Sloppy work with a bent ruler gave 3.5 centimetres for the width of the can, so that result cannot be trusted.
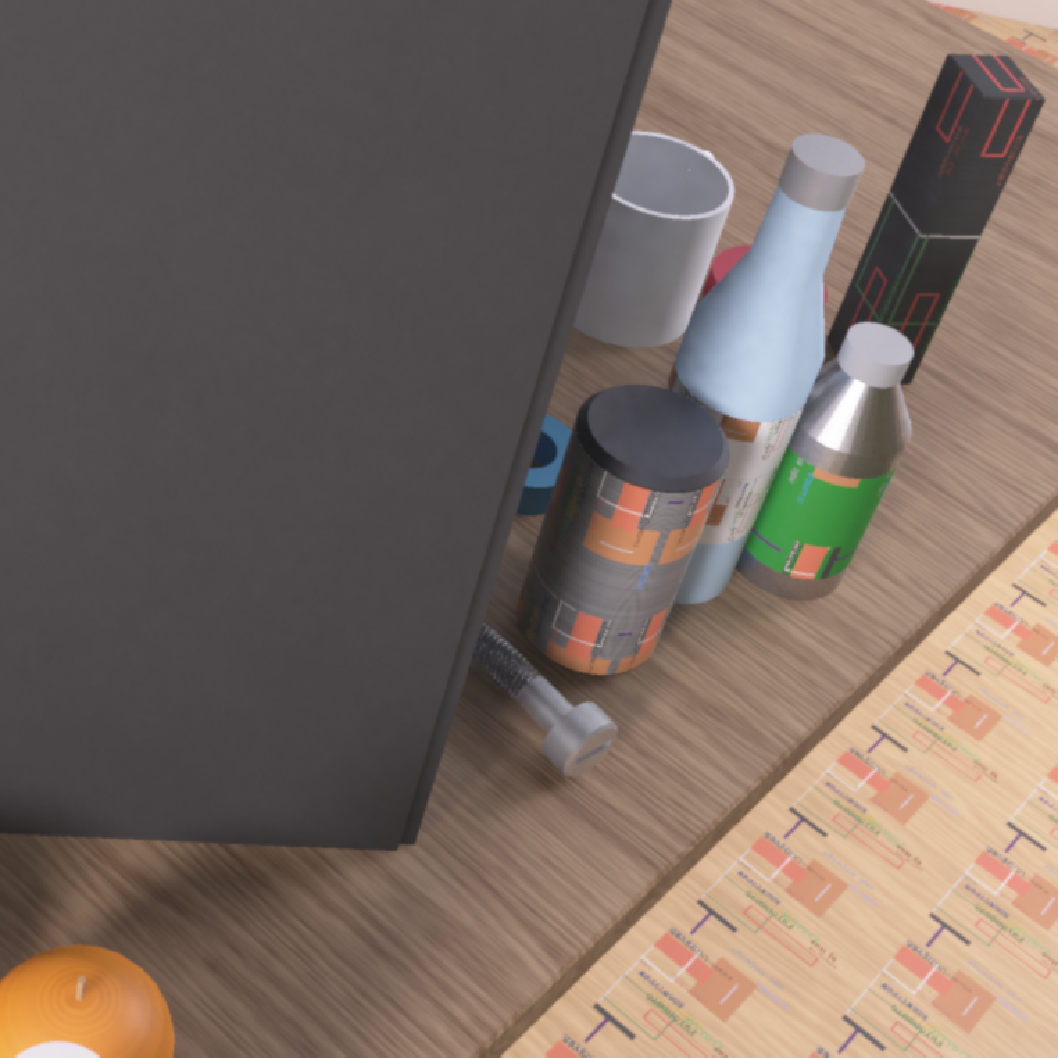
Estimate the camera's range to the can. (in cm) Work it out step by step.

True size: about 6.4 cm
Endpoints: (548, 506), (691, 554)
Size in pixels = sqrt((691 - 548)^2 + (554 - 506)^2) = 151 px
Focal length: about 1840 px
Distance = focal length * true size / size in pixels = 1840 * 6.4 / 151 = 78.0 cm
